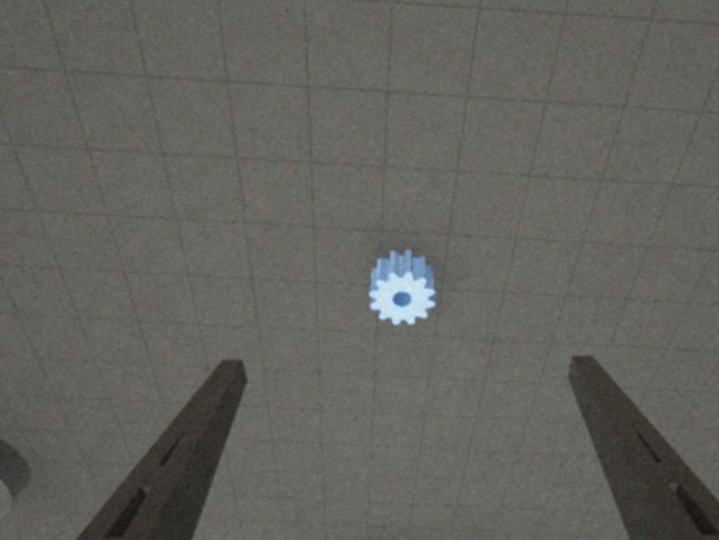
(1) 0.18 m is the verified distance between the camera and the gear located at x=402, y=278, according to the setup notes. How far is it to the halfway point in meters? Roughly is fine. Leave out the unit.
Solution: 0.09
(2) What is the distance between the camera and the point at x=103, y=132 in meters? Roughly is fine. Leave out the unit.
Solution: 0.17
